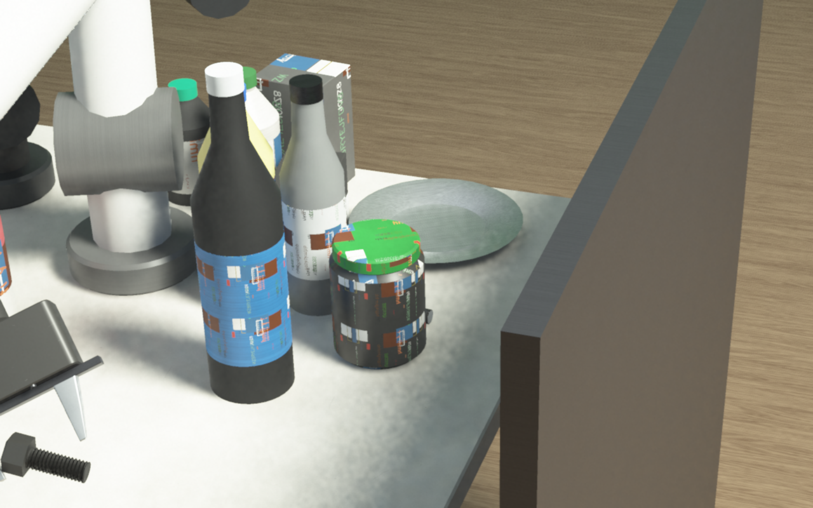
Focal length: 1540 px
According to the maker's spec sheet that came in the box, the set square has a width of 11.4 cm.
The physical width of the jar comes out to 8.4 cm.
